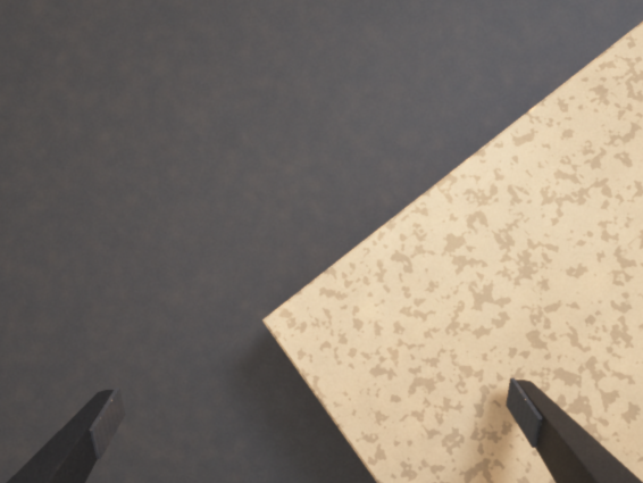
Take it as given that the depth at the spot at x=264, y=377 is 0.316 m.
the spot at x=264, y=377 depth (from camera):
0.316 m
